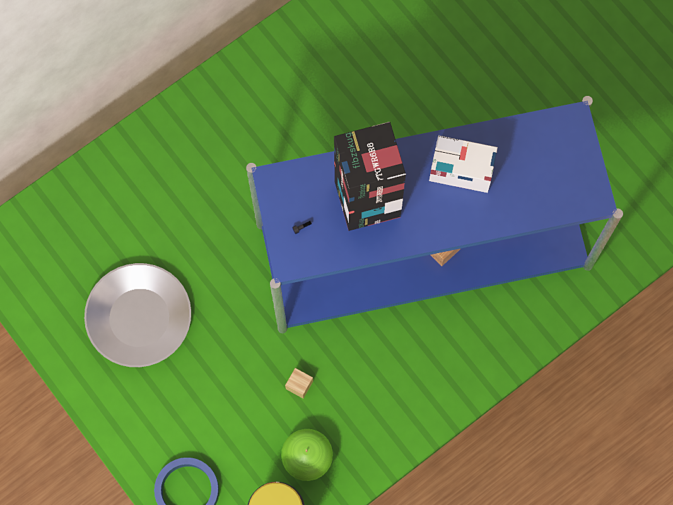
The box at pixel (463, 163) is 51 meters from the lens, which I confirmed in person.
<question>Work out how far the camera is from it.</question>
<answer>That 51 meters doesn't fit this picture. I'd estimate 2.2 meters.</answer>
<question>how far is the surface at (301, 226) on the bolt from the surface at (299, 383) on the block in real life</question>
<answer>0.3 meters</answer>
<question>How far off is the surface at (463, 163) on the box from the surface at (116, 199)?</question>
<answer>0.6 meters</answer>
